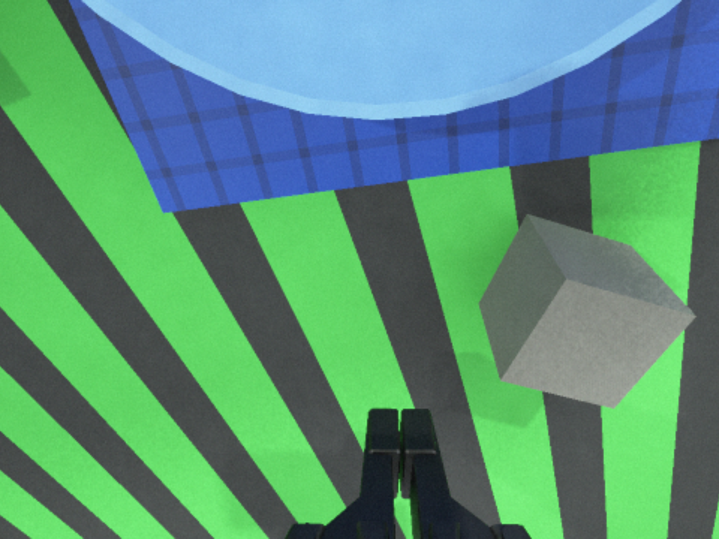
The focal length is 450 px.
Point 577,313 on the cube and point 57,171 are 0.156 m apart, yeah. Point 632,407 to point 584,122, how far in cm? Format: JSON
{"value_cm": 12.6}
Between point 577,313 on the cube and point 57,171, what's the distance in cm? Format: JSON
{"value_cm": 15.6}
